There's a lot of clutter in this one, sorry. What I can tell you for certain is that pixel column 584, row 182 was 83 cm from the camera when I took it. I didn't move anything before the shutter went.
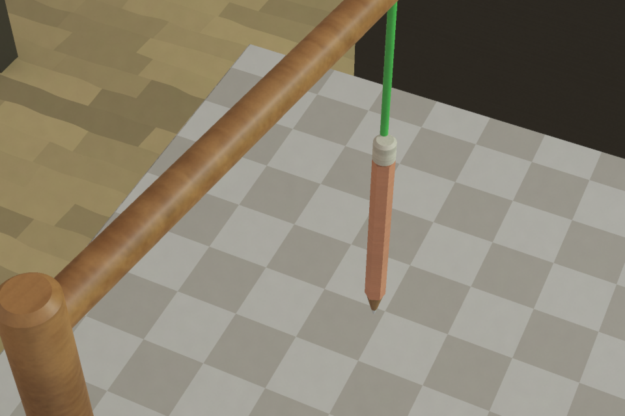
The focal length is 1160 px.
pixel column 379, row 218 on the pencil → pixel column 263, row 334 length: 35.6 cm
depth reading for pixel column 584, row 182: 83 cm
